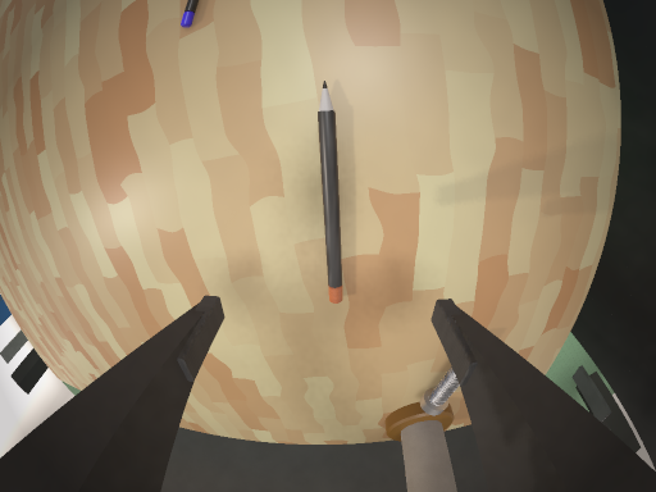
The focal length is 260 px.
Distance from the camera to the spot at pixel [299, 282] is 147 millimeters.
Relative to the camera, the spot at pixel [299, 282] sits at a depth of 147 millimeters.
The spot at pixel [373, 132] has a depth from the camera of 110 millimeters.
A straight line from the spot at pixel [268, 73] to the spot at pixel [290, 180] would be 53 millimeters long.
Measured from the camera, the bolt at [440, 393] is 172 millimeters away.
